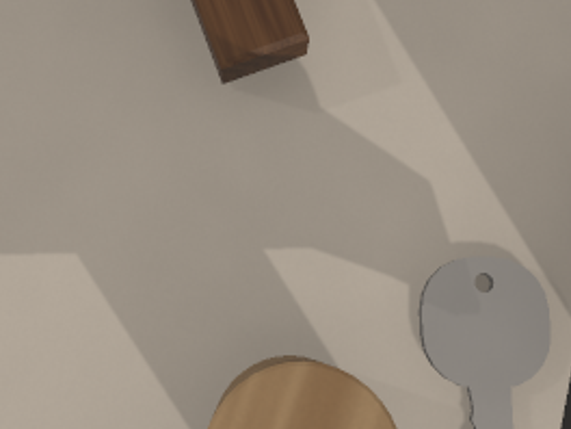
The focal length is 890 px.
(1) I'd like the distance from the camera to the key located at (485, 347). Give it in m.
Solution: 0.184 m.
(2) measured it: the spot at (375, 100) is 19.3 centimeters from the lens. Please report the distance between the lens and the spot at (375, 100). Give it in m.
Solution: 0.193 m.
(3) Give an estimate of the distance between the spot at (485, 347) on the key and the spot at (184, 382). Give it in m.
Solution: 0.061 m.
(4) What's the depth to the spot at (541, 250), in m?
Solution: 0.19 m.
